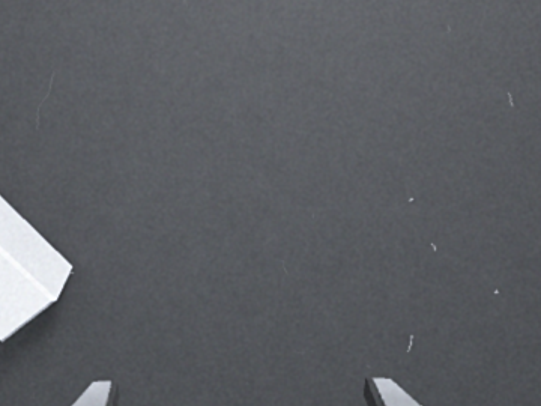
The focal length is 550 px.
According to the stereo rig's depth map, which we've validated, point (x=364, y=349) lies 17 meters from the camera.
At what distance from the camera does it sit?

About 0.275 meters, going by the photo. Is 17 meters a typo?

